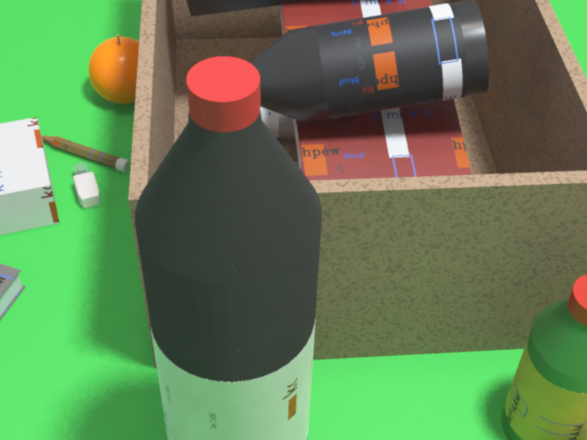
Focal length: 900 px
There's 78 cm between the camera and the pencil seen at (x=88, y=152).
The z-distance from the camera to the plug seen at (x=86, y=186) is 74.6 cm.
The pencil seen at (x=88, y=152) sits 78 cm from the camera.
